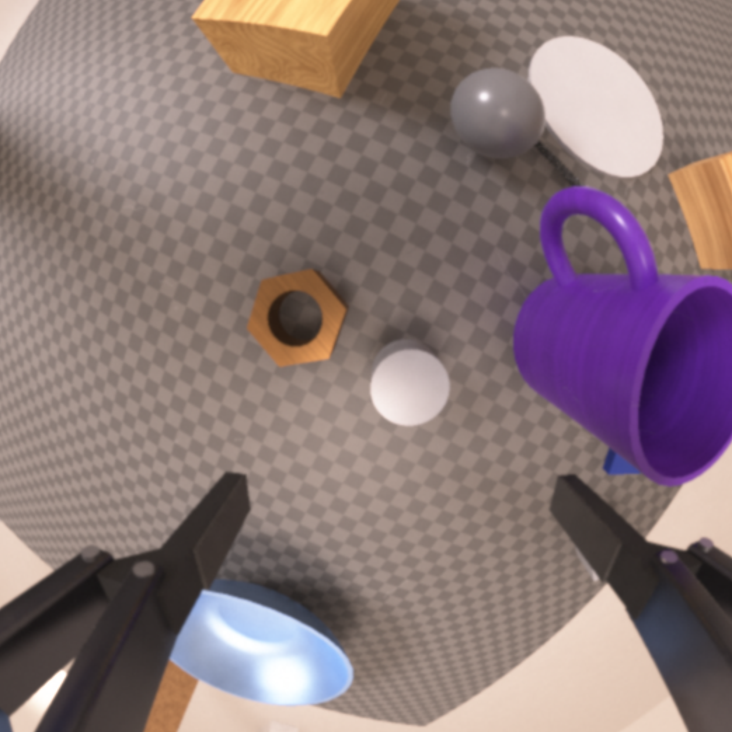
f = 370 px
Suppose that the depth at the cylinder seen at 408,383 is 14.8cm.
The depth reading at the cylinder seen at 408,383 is 14.8cm.
